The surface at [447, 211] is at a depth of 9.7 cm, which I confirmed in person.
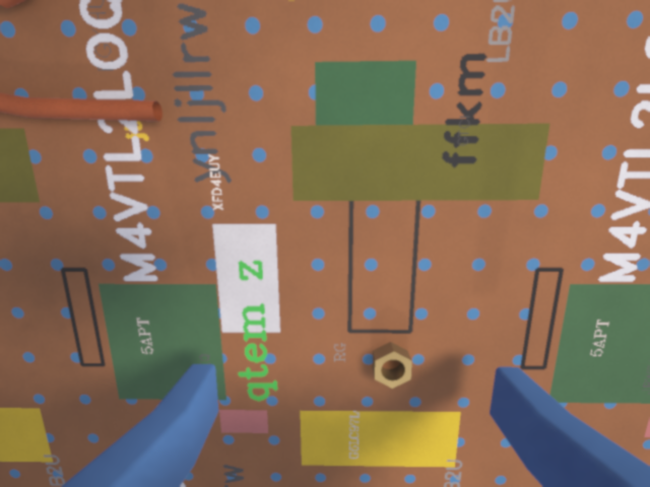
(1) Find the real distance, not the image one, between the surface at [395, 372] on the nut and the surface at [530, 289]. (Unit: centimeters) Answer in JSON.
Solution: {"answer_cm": 5.1}
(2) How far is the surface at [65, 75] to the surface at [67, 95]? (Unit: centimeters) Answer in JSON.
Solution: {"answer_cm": 0.5}
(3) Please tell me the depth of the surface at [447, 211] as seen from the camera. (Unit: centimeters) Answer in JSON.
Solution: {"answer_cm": 9.7}
